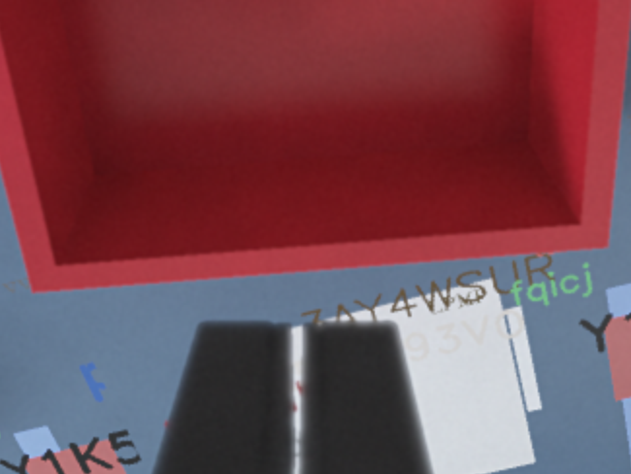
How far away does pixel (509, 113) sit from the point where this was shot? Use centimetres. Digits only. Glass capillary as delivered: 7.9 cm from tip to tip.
19.6

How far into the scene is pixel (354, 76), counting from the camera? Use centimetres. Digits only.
19

